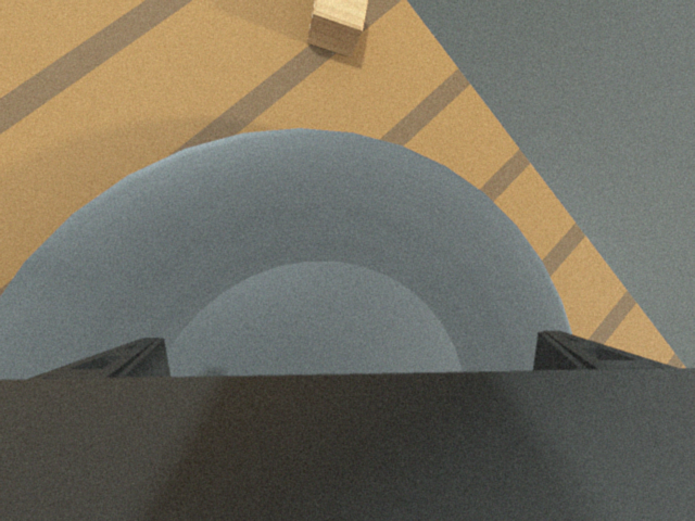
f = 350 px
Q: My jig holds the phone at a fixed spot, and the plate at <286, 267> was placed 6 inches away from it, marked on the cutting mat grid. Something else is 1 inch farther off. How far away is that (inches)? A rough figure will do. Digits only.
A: 7
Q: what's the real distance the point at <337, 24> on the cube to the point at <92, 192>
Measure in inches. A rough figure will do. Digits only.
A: 5
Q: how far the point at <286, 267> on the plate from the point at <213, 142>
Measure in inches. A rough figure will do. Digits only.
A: 2
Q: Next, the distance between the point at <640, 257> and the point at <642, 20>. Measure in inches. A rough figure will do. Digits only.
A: 36
